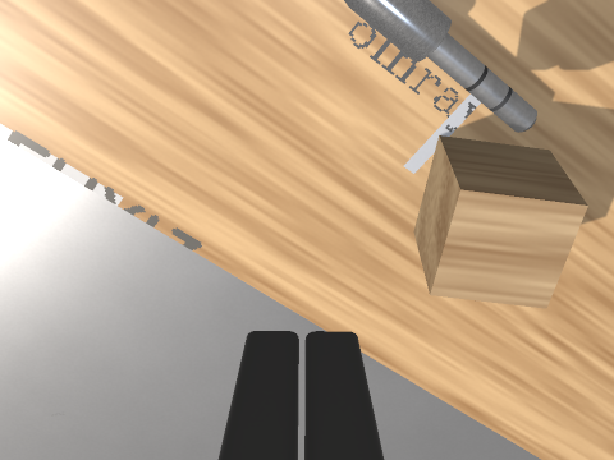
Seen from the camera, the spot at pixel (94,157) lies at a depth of 0.171 m.
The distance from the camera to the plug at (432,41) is 0.146 m.
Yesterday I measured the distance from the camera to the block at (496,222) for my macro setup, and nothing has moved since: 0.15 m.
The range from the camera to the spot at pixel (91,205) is 0.178 m.
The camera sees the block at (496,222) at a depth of 0.15 m.
